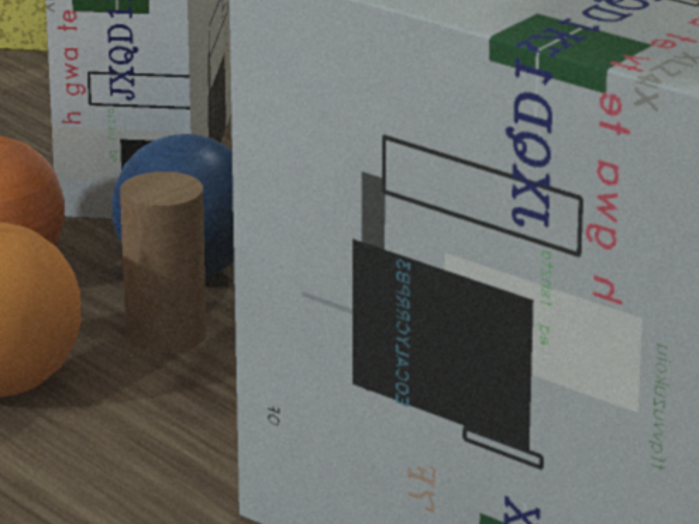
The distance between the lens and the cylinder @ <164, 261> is 108.5 centimeters.
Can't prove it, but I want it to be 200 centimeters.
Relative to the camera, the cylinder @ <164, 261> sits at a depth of 108.5 centimeters.
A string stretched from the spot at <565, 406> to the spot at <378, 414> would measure 7.6 centimeters.
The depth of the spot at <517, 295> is 88.3 centimeters.
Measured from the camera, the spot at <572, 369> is 87.9 centimeters away.
